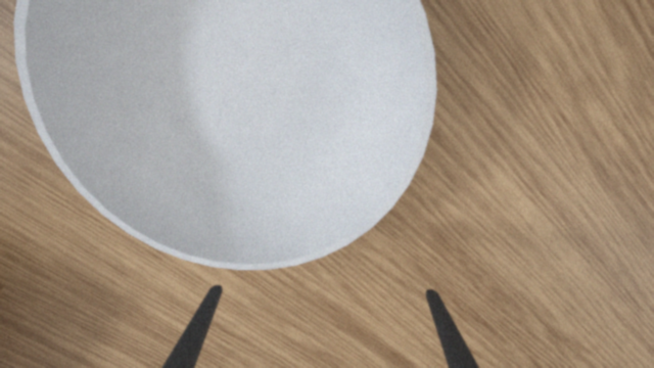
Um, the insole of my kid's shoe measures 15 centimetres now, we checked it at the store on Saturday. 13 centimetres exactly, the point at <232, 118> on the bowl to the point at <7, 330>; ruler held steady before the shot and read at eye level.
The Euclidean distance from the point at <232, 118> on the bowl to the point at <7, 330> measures 13 centimetres.
